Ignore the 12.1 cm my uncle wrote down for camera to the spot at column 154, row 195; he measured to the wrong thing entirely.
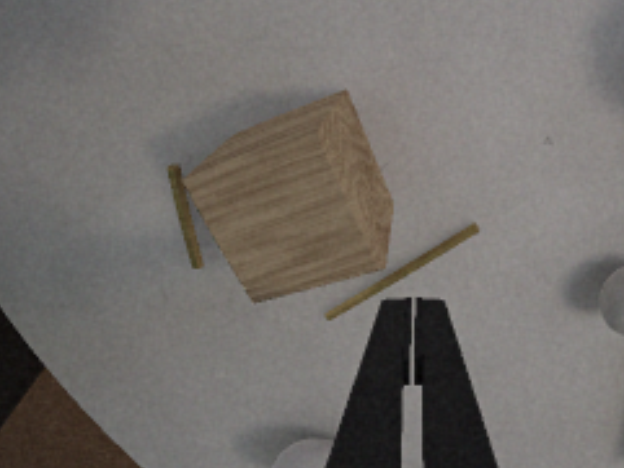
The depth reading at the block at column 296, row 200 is 9.5 cm.
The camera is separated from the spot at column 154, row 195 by 14.6 cm.
